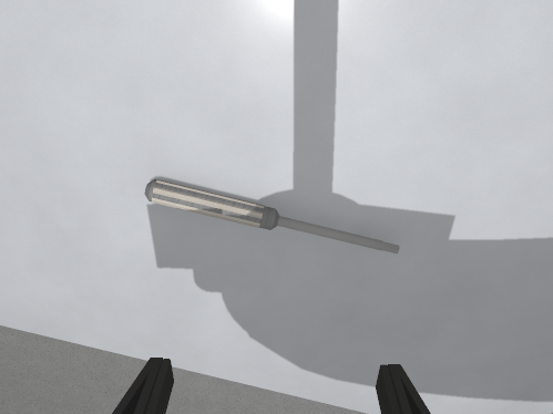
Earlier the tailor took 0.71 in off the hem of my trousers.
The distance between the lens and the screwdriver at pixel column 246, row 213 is 9 in.
